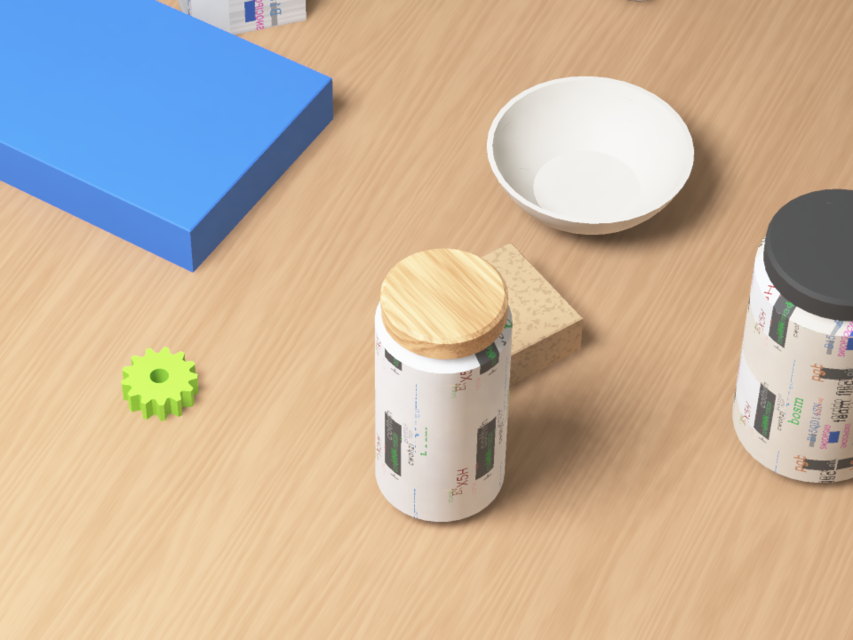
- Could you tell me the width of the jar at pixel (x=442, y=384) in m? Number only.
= 0.06
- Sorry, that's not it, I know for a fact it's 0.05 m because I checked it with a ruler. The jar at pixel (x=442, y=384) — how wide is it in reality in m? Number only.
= 0.05
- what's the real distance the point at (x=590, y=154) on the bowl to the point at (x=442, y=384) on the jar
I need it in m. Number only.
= 0.23
